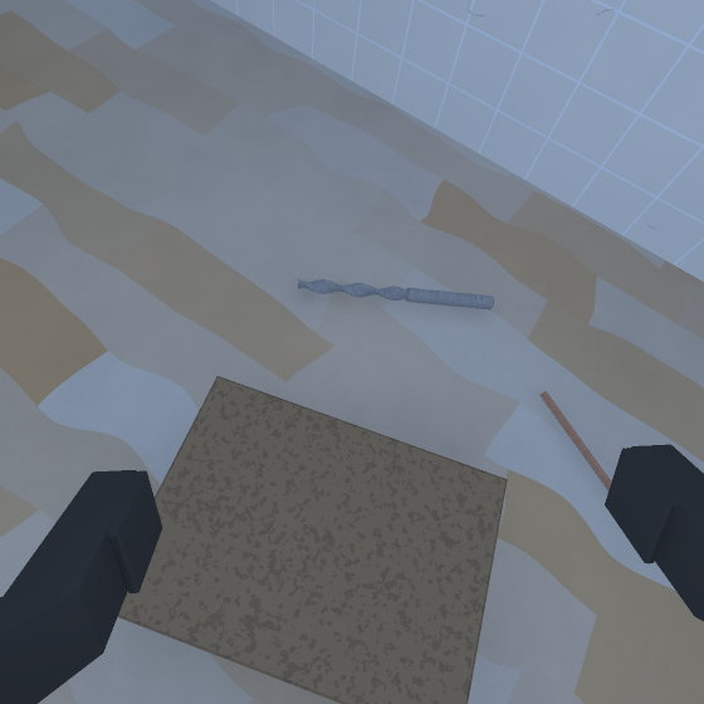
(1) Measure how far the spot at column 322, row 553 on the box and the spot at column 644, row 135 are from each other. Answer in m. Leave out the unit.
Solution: 0.283
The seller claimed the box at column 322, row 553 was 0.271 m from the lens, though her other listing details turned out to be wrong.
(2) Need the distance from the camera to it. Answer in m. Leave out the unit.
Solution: 0.135
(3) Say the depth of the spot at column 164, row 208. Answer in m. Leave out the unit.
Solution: 0.214
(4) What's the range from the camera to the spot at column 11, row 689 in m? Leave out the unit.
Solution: 0.066
